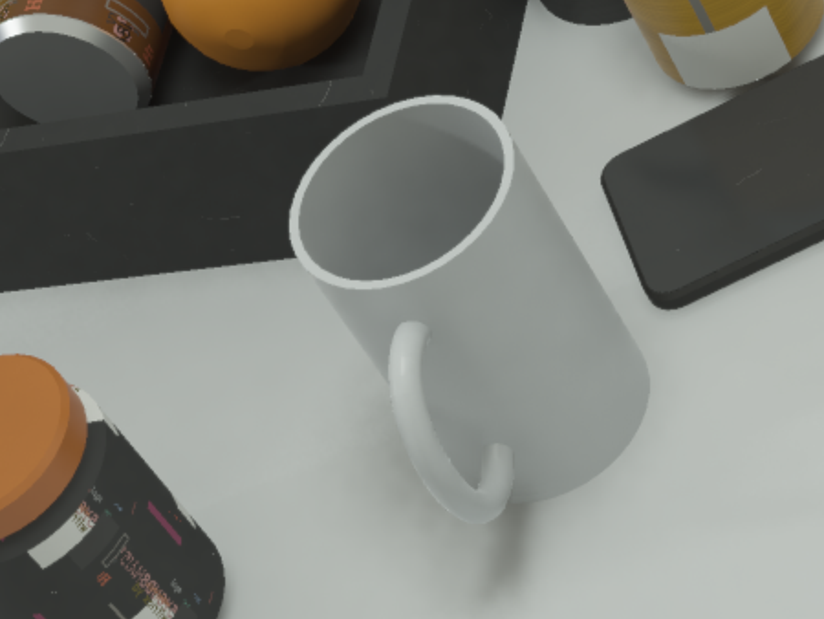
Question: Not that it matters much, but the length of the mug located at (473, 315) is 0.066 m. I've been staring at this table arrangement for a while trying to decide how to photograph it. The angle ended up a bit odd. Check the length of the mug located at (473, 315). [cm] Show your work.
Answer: Physical size: about 6.6 cm (as stated)
Answer: 6.6 cm
